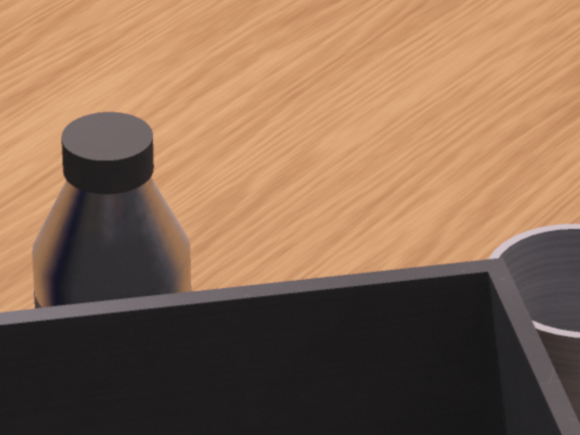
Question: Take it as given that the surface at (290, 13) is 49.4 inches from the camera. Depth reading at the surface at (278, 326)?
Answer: Roughly 34.2 inches

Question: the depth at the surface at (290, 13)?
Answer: 49.4 inches

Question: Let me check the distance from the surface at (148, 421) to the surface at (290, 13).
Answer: Roughly 16.2 inches

